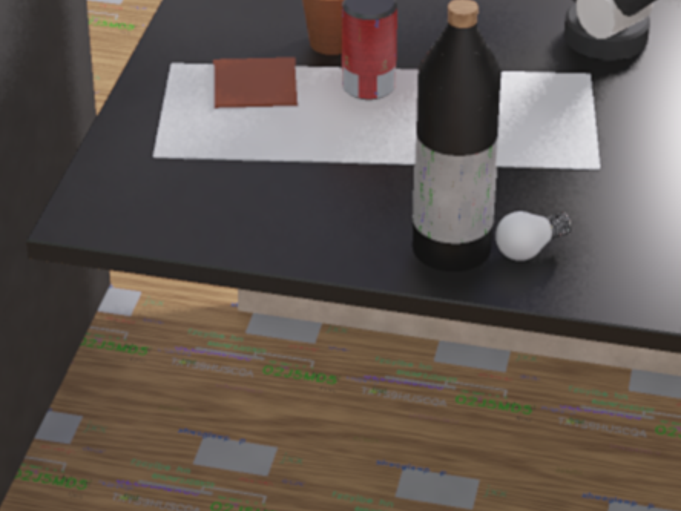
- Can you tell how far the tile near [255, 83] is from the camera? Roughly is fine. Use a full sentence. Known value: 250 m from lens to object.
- It looks closer to 251 cm, so I'd double-check that 250 m.
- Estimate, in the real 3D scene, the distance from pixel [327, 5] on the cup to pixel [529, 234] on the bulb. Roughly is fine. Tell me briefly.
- ~47 cm
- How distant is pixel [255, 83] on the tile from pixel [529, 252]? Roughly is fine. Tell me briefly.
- About 47 cm, straight-line.
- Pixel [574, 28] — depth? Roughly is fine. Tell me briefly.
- About 256 cm.
